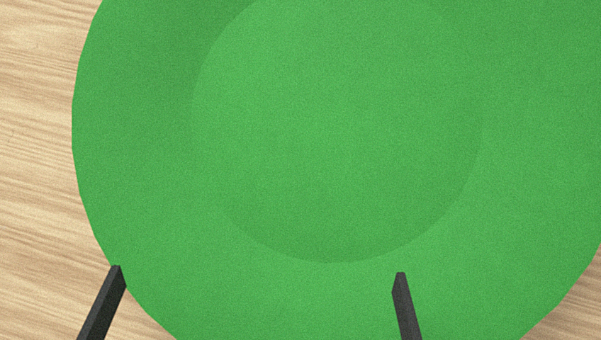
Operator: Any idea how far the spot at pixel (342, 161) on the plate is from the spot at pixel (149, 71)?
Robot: Straight line: 4 in.
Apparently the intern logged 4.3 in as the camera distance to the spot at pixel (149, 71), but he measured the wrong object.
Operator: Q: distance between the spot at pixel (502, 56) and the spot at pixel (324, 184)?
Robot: My estimate is 3.8 in.
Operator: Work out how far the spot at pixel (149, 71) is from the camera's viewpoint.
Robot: That's 7.7 in.
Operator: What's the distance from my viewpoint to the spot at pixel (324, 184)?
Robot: About 7.4 in.
